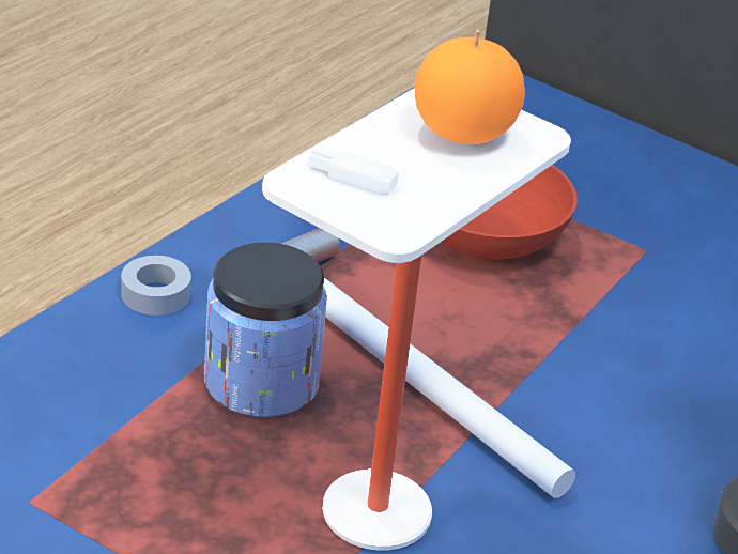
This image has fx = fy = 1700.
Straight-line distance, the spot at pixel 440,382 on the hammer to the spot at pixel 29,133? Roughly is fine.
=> Around 2 meters, point to point.
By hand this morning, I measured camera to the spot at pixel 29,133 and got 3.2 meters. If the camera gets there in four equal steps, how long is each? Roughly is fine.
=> That would be 0.8 meters.
